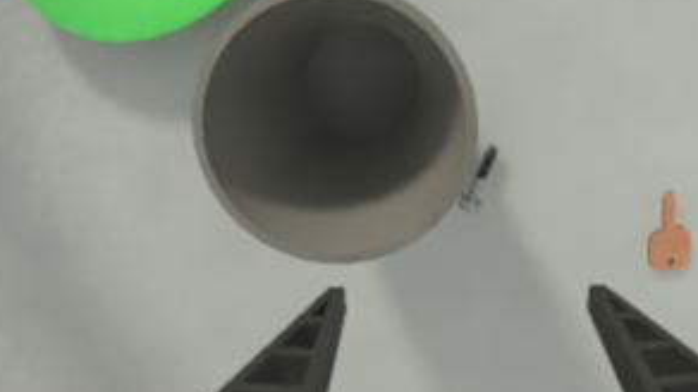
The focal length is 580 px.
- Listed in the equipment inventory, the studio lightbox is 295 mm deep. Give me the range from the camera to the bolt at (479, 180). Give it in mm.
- 237 mm.
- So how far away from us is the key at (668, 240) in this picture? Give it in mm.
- 239 mm.
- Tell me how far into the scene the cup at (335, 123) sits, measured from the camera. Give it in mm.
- 239 mm.
